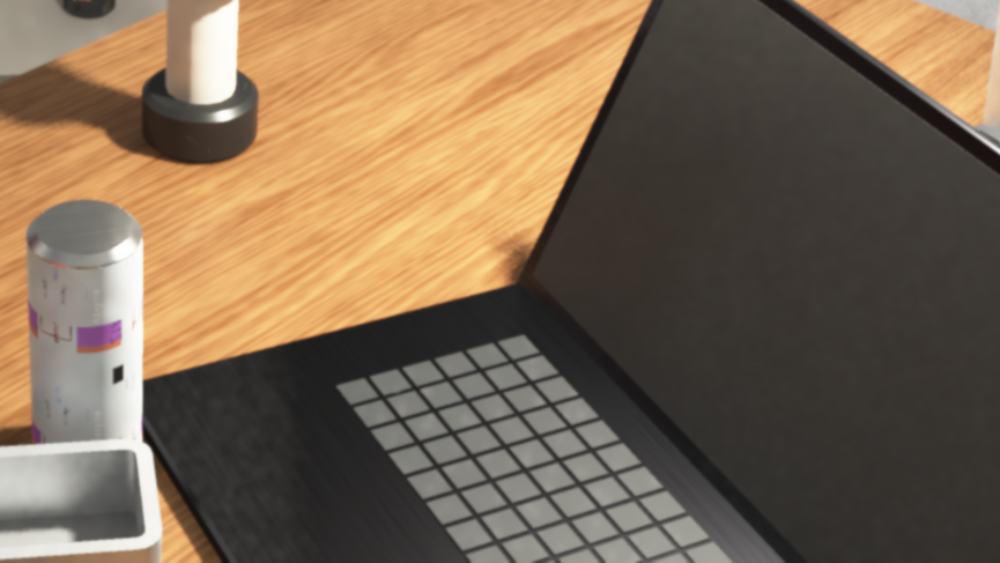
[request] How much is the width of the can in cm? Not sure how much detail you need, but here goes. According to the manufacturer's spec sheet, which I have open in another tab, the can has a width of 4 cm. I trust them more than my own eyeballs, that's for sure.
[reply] Using the given value, 4 centimetres.
